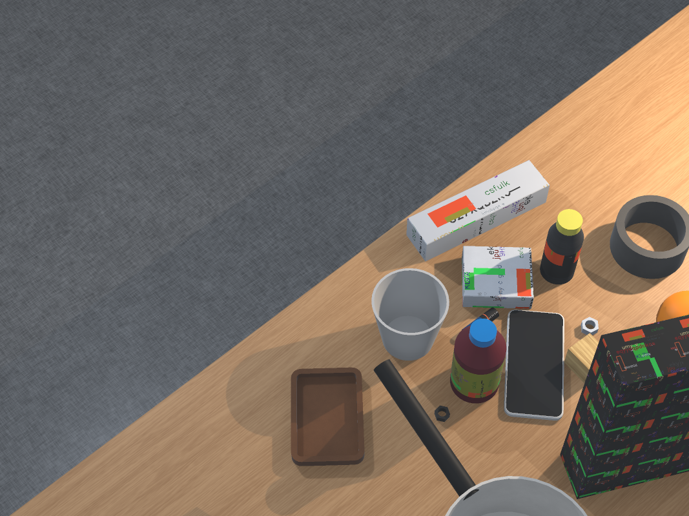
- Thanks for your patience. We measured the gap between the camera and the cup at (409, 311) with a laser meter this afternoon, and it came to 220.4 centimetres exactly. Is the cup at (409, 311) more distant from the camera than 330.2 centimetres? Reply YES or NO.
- NO
